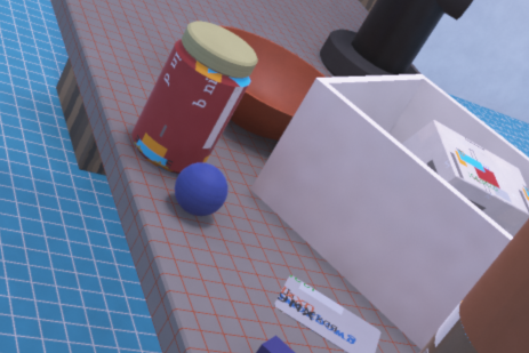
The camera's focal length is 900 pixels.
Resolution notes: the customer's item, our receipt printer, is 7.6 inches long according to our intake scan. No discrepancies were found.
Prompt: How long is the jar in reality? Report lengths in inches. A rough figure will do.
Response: About 5 inches

